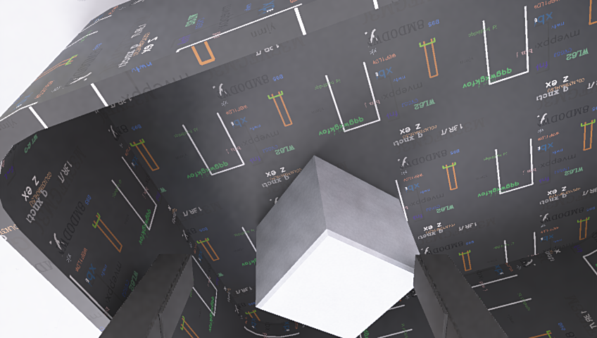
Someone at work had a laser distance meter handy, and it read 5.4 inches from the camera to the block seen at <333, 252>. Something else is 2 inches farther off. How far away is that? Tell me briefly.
That would be 7.4 inches.
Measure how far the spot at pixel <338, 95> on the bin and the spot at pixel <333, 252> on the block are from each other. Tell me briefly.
It comes to 2 inches.
